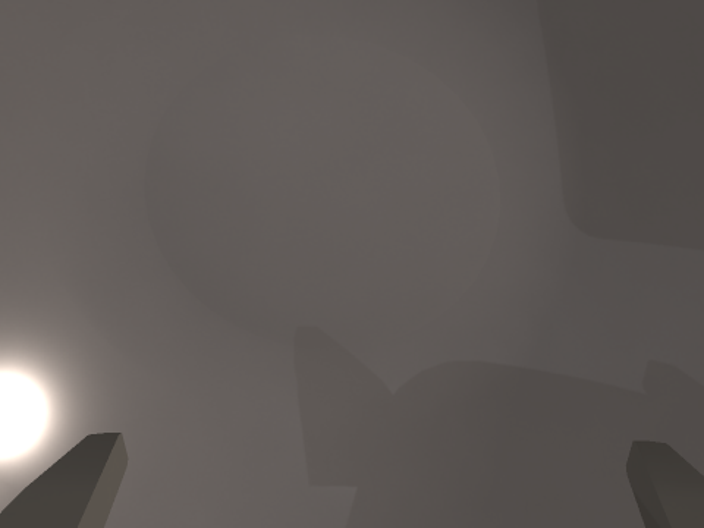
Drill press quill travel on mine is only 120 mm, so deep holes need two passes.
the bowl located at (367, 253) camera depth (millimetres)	147
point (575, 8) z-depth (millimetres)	107
